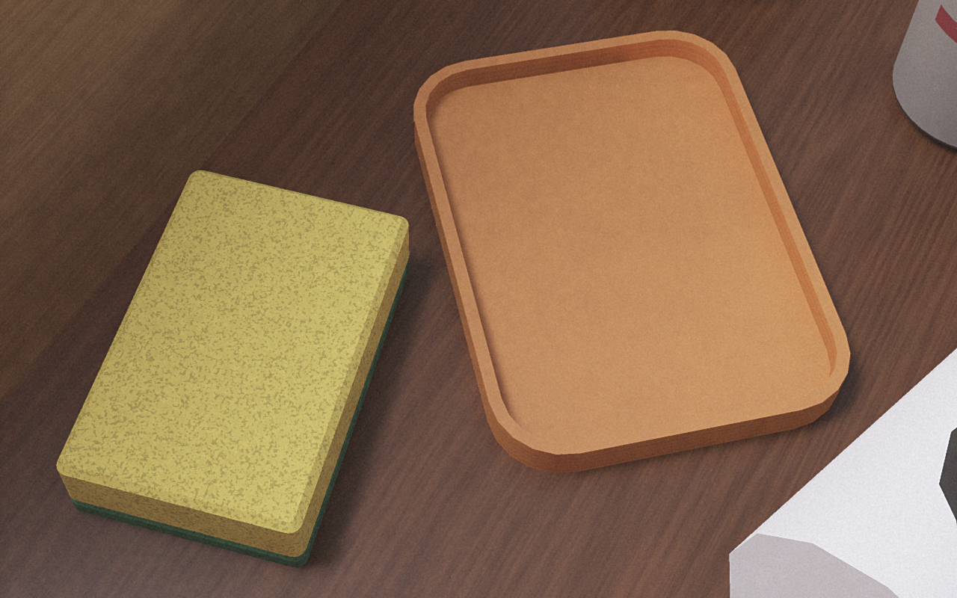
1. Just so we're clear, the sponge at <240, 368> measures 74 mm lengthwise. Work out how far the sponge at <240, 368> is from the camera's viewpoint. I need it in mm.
290 mm
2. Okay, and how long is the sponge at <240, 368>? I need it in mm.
74 mm
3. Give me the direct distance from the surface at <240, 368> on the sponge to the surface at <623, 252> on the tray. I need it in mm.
88 mm
